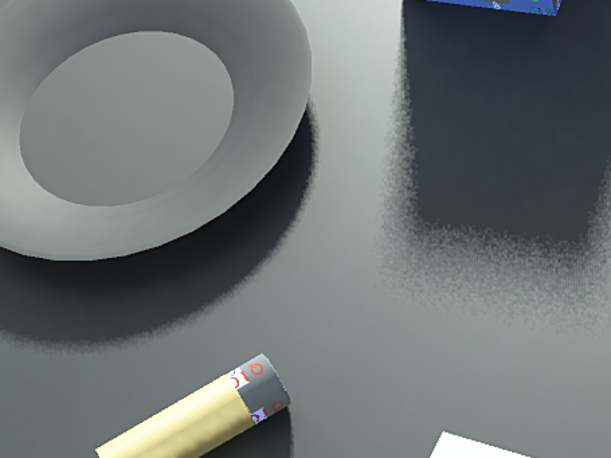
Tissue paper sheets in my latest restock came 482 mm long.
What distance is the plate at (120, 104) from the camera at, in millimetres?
1053
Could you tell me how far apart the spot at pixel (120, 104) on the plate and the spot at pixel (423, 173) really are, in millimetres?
134
